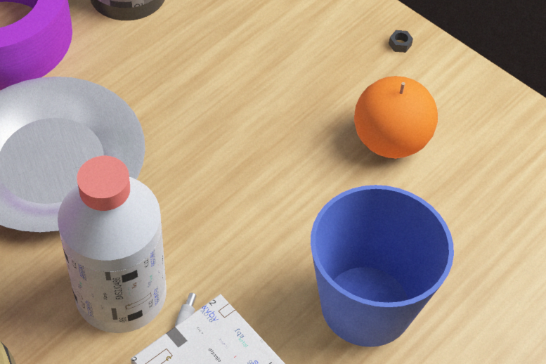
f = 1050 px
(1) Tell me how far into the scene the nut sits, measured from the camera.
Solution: approximately 84.5 cm
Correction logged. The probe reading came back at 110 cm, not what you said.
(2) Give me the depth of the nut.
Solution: 110 cm
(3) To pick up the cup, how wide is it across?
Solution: approximately 11.1 cm
